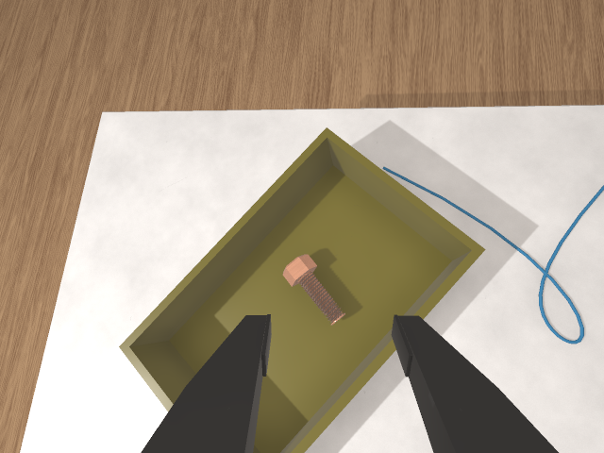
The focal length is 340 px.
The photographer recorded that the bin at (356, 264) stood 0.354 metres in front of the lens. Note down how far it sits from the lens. 0.354 metres.
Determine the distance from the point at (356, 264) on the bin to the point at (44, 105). About 1.501 metres.
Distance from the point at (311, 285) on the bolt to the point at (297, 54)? About 1.051 metres.
